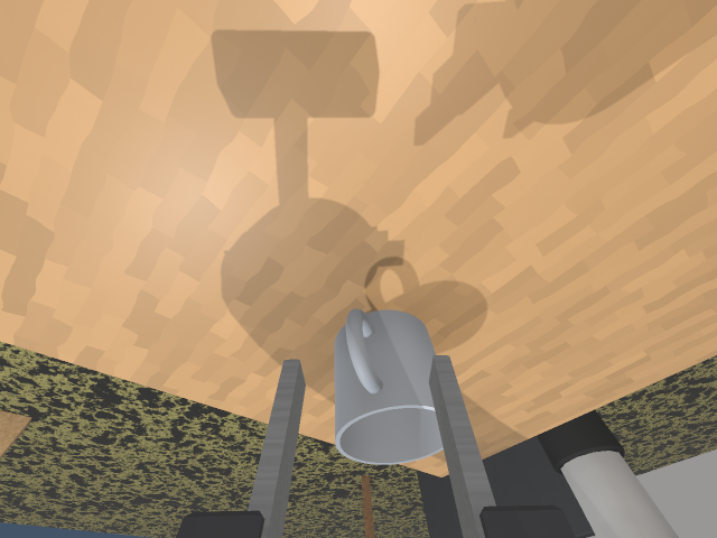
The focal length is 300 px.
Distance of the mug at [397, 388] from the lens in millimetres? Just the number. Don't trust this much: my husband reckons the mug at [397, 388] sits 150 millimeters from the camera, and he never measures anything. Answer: 175
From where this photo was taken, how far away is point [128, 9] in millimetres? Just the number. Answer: 118
